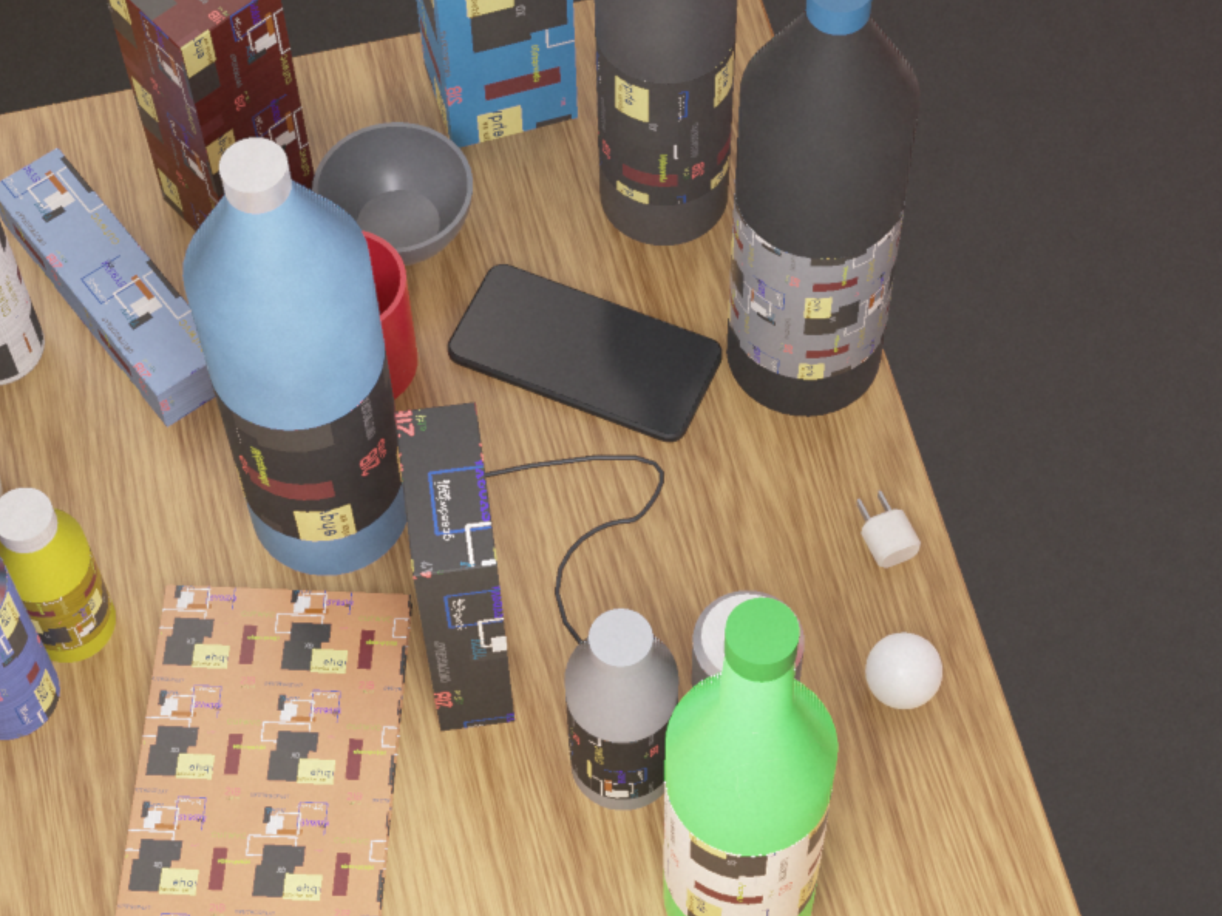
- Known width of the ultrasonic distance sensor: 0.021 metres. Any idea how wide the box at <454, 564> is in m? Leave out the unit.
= 0.039
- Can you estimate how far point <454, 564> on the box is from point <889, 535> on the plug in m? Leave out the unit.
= 0.288
